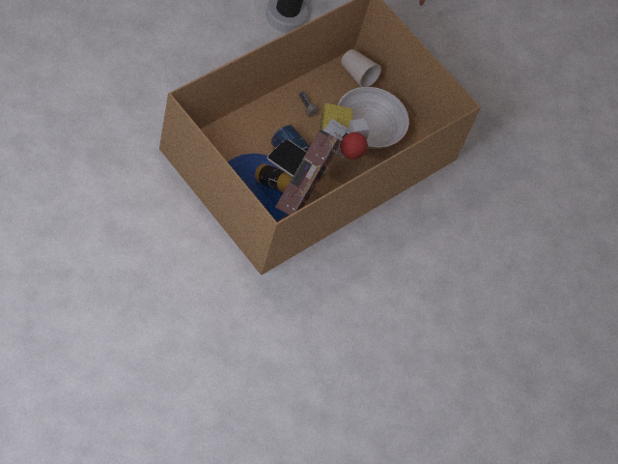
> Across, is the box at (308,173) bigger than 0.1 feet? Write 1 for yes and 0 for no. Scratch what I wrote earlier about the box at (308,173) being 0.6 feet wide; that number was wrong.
1.
